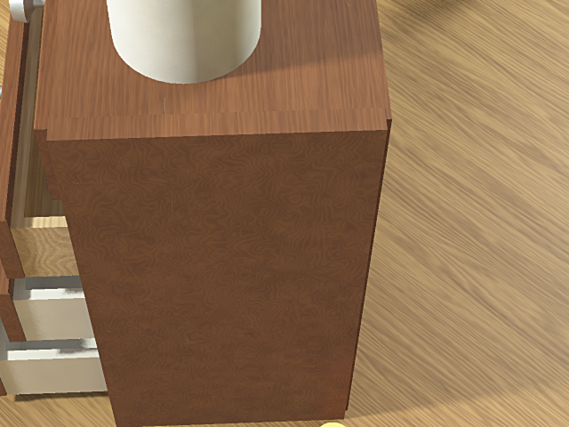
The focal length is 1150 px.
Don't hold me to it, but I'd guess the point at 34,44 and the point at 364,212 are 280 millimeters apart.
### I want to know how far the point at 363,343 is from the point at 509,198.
205 millimeters

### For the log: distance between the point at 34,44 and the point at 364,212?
284 millimeters

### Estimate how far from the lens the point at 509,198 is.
1057 millimeters

